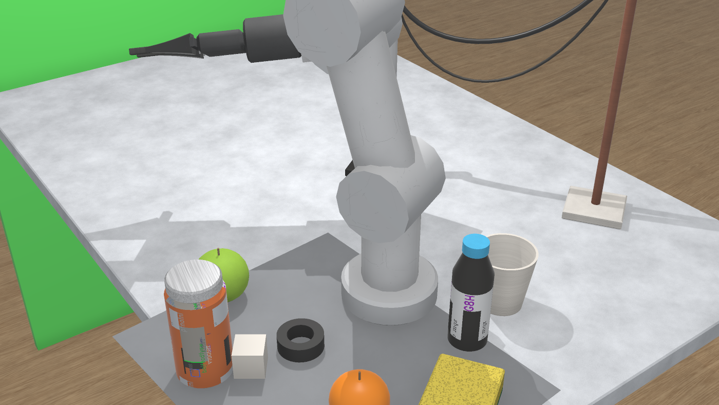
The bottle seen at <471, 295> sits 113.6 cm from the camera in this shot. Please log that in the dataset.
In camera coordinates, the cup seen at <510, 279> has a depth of 120.4 cm.
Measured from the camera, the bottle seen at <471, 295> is 113.6 cm away.
